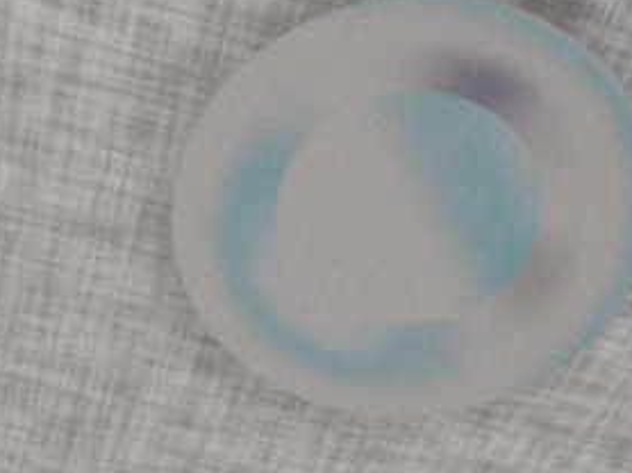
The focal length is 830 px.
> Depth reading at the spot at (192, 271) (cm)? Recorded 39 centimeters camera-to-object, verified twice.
That's 39 centimetres.
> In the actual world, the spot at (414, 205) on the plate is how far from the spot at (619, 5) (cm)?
Straight line: 12.4 centimetres.
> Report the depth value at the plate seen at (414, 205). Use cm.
That's 39.2 centimetres.
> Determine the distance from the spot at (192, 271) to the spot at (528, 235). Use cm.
It comes to 16.2 centimetres.
